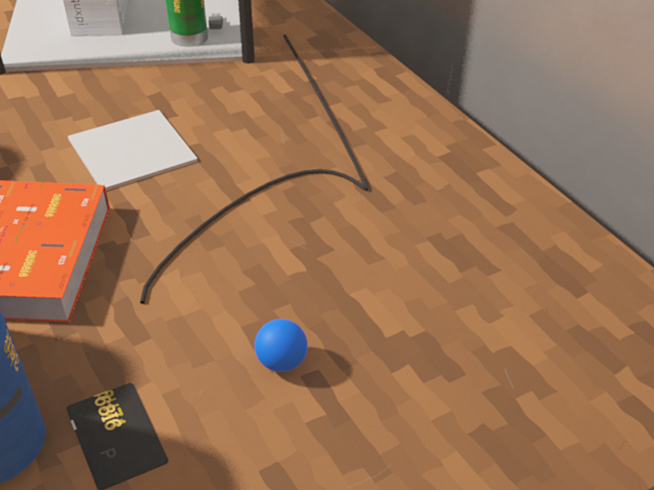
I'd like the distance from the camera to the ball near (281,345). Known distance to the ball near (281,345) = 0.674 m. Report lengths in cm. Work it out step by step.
Depth ≈ 67.4 cm (from the question)
There's nothing to calculate: the depth is 67.4 cm.
